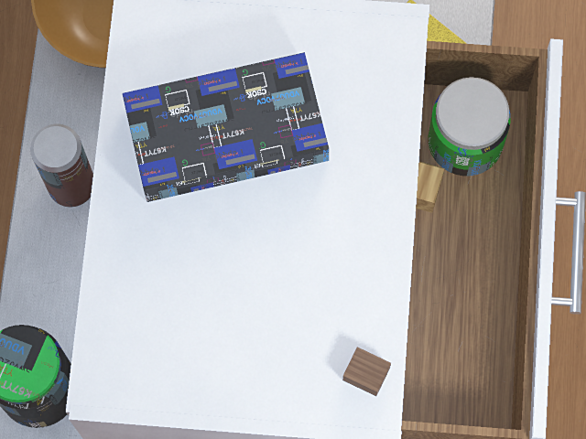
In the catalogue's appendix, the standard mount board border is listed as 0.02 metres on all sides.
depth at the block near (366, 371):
1.66 metres
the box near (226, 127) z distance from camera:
1.71 metres
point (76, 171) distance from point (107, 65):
0.2 metres
